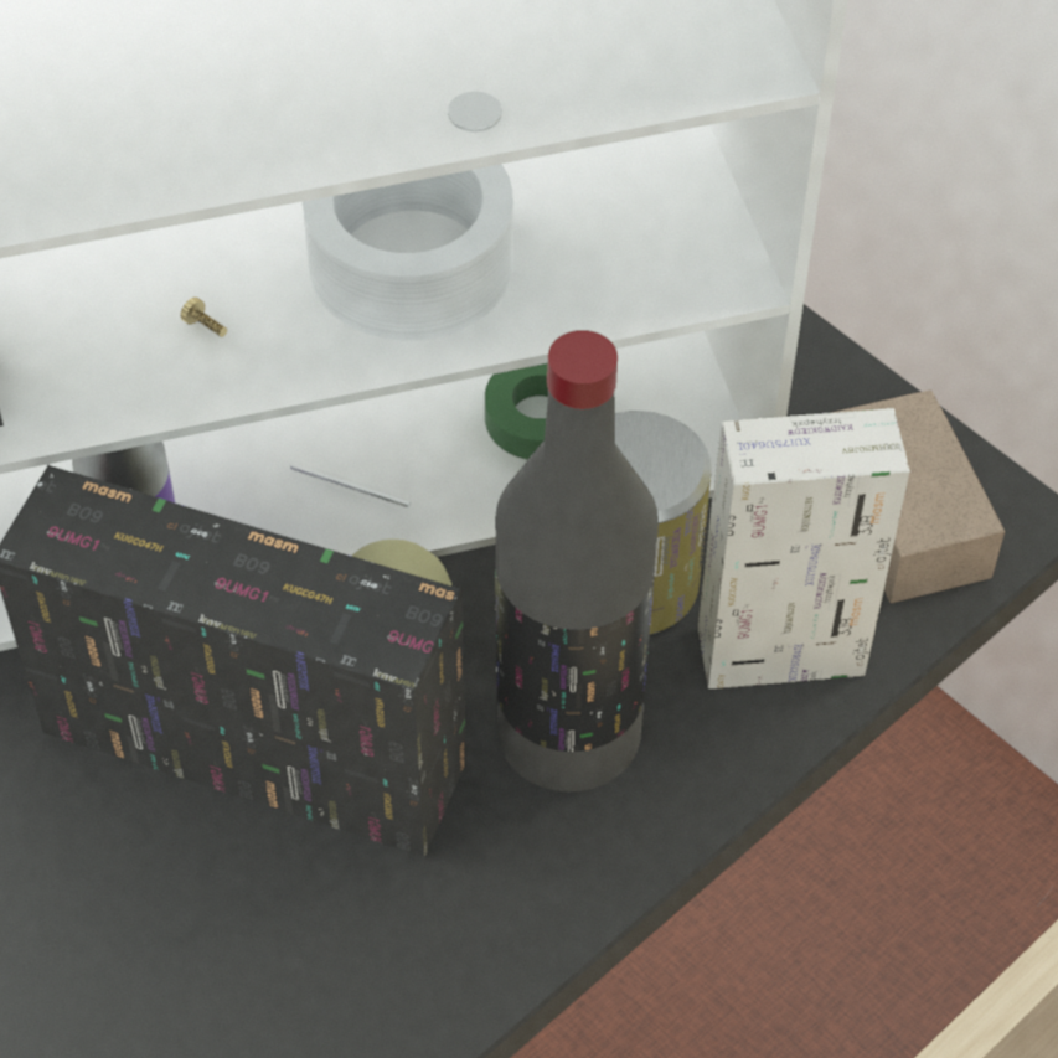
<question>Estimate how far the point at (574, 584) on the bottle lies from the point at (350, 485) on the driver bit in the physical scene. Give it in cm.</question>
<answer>The distance from the point at (350, 485) on the driver bit to the point at (574, 584) on the bottle is 28.7 cm.</answer>
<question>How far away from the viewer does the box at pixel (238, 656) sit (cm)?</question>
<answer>Seen from the camera, the box at pixel (238, 656) lies at a depth of 110.8 cm.</answer>
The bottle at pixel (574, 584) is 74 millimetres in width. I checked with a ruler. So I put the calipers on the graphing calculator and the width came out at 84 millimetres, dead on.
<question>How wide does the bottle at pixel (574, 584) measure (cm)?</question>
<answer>The bottle at pixel (574, 584) has a width of 7.4 cm.</answer>
